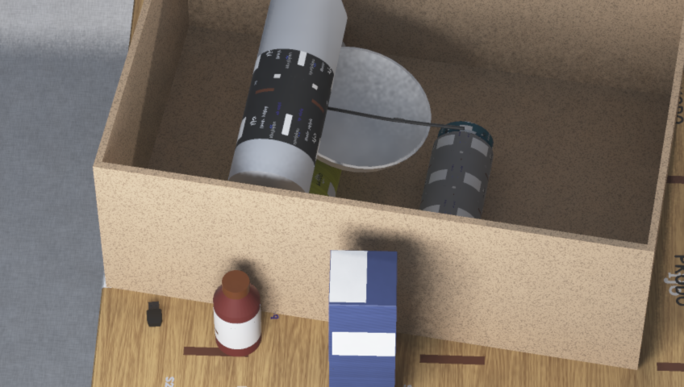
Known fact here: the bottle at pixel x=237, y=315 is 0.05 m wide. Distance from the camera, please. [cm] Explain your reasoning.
Actual size ≈ 5.0 cm (as stated)
Endpoints: (214, 314), (260, 312)
Size in pixels = √((260 - 214)² + (314 - 312)²) = 46 px
Focal length ≈ 2910 px
Depth = focal length × actual size / size in pixels = 2910 × 5.0 / 46 = 316.3 cm
